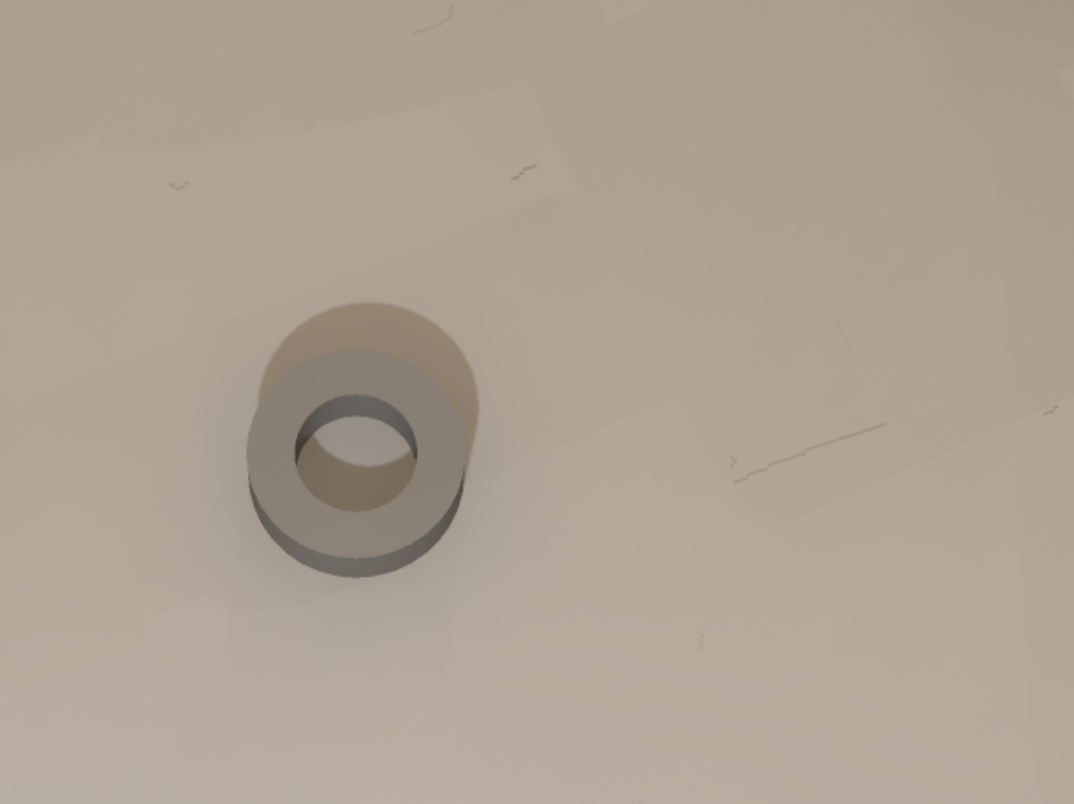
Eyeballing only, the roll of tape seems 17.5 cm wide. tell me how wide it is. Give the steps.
Depth ≈ 115.6 cm
Opposite edges: (247, 462), (463, 462)
Span in the image = 463 − 247 = 216 px
Focal length ≈ 4440 px
Physical span = depth × span in the image / focal length = 115.6 × 216 / 4440 = 5.6 cm
